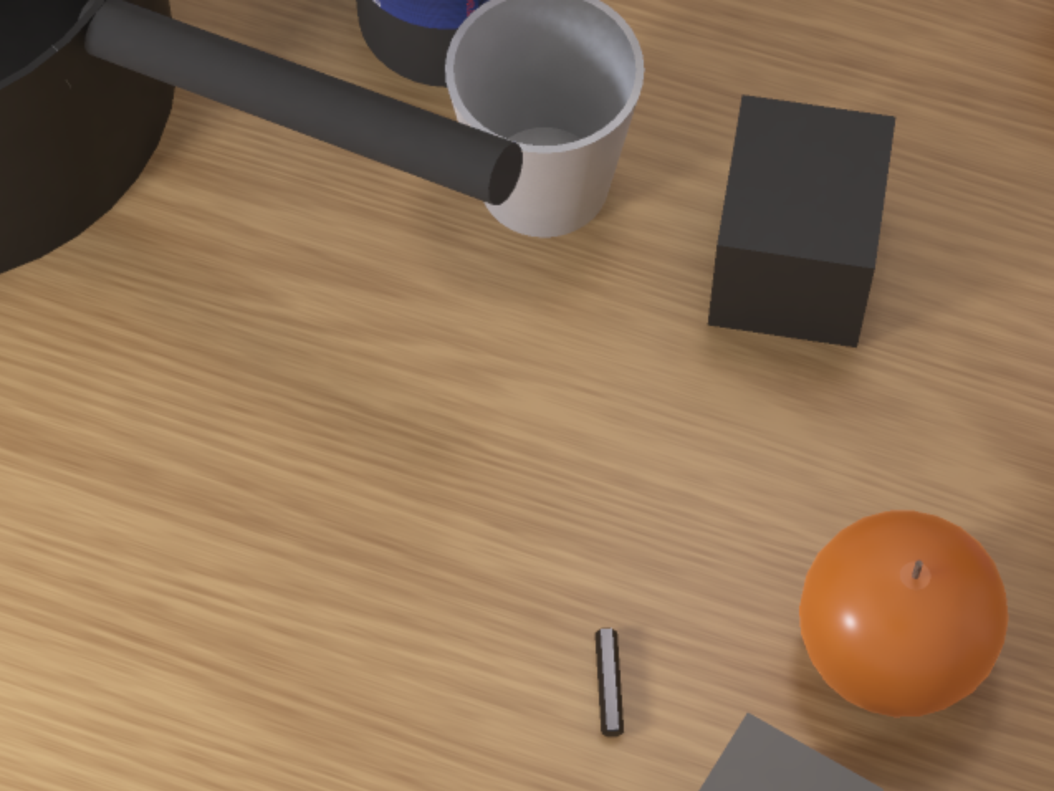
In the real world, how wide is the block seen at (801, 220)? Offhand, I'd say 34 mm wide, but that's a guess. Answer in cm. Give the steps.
Depth ≈ 95.8 cm
Opposite edges: (723, 210), (879, 232)
Span in the image = √((879 - 723)² + (232 - 210)²) = 158 px
Focal length ≈ 2650 px
True span = depth × span in the image / focal length = 95.8 × 158 / 2650 = 5.7 cm
